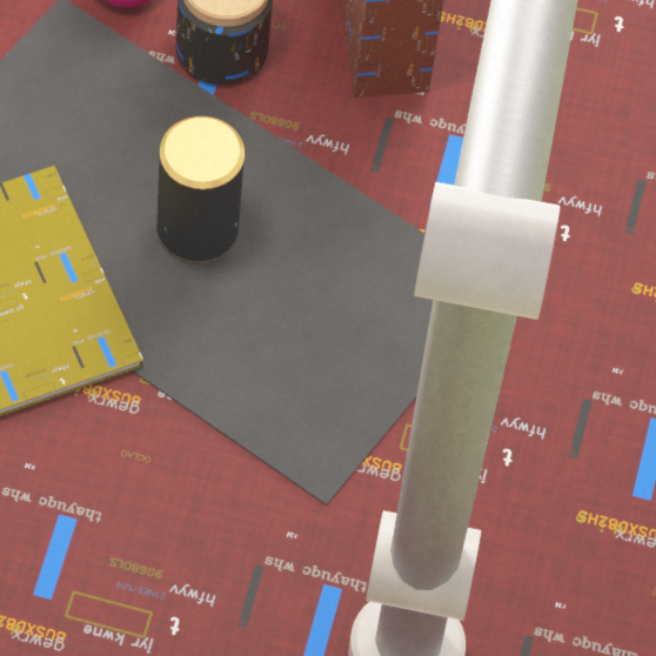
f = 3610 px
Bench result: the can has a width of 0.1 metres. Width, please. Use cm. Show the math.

Actual span: about 10.0 cm (given)
So the width is 10.0 cm.
